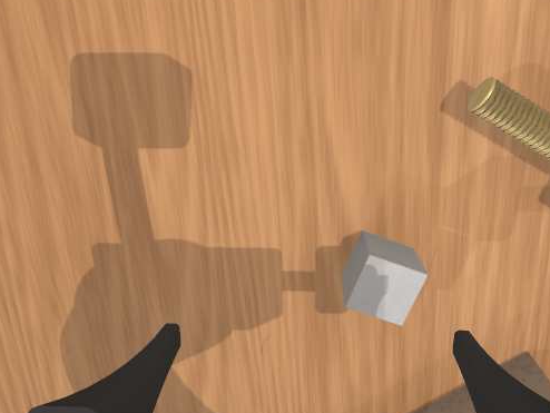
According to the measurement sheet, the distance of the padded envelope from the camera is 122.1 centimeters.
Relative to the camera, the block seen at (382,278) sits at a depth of 18.7 centimeters.
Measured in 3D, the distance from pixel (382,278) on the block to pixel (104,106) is 14.7 centimeters.
